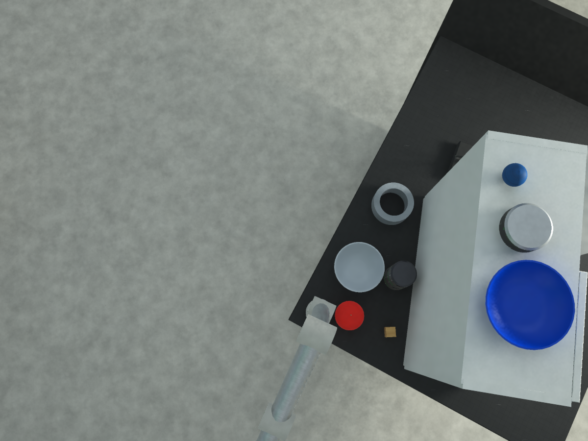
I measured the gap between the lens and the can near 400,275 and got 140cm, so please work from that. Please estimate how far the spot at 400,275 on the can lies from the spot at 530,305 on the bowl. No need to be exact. about 44cm
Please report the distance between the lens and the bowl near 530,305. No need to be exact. about 99cm
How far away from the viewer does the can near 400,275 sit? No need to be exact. 140cm
